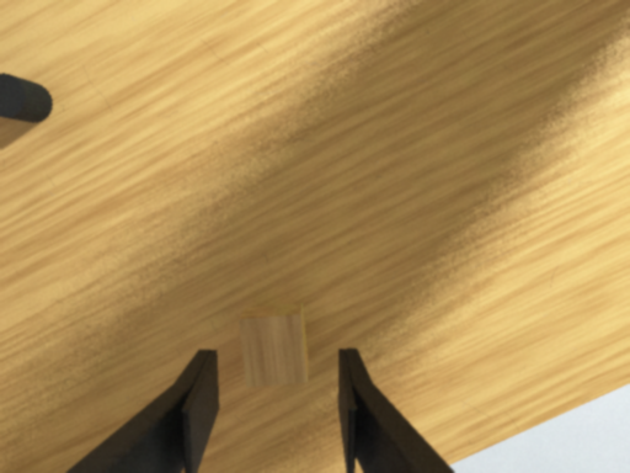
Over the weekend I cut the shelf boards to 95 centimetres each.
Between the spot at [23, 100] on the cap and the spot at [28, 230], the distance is 6.8 centimetres.
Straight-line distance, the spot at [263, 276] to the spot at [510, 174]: 13.5 centimetres.
